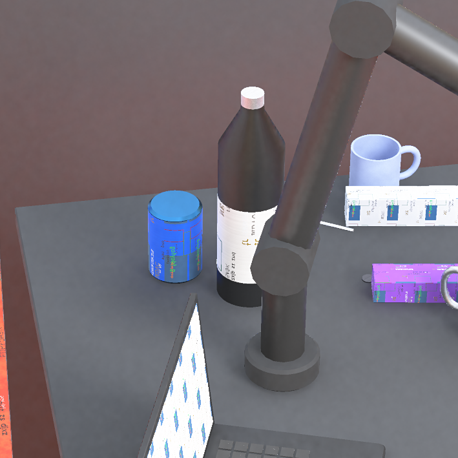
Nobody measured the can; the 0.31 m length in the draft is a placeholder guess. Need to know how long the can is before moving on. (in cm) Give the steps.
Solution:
Depth ≈ 277.4 cm
Edges: (175, 190), (175, 283)
Size in pixels = 283 − 190 = 93 px
Focal length ≈ 2030 px
Physical size = depth × size in pixels / focal length = 277.4 × 93 / 2030 = 12.7 cm
